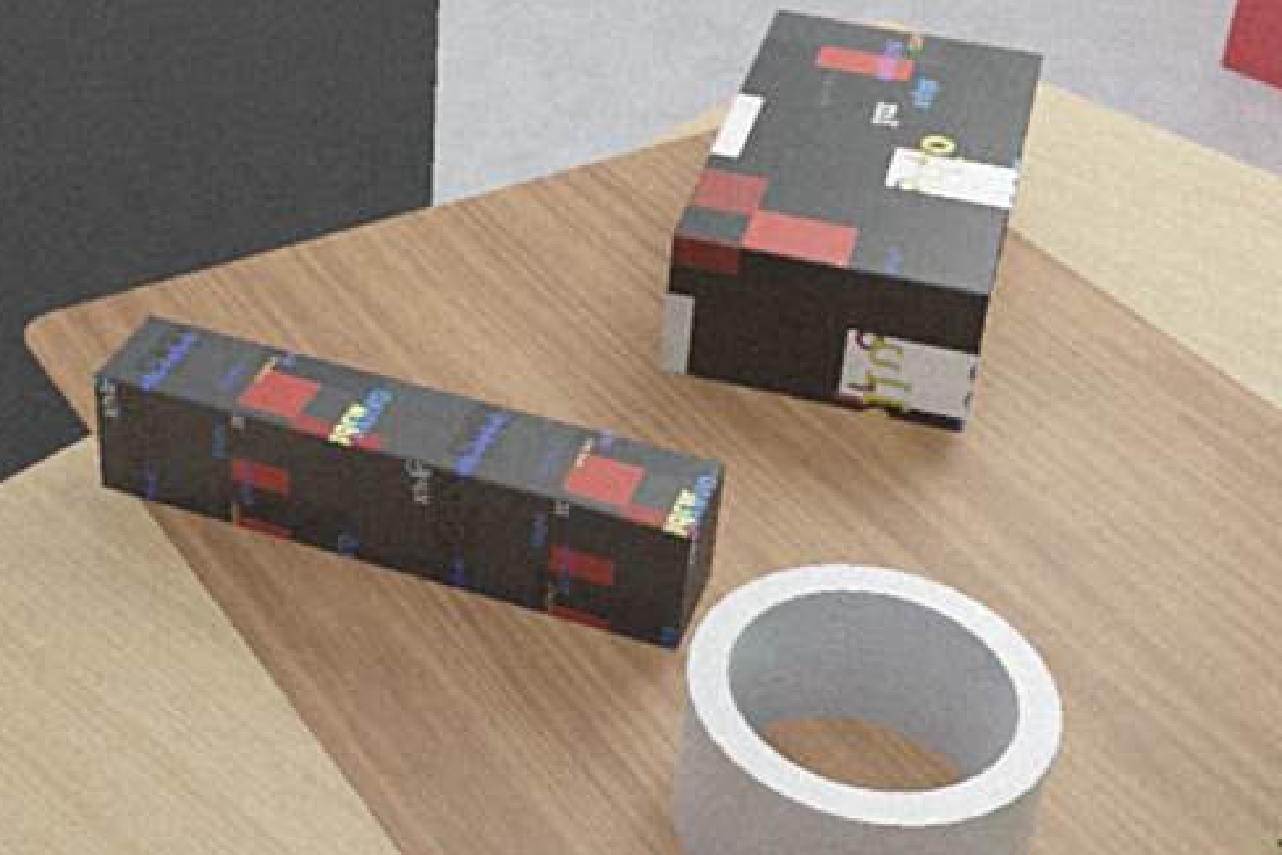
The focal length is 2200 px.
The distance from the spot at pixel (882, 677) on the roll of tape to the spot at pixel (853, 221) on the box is 0.19m.
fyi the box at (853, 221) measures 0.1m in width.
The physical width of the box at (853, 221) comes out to 0.1m.
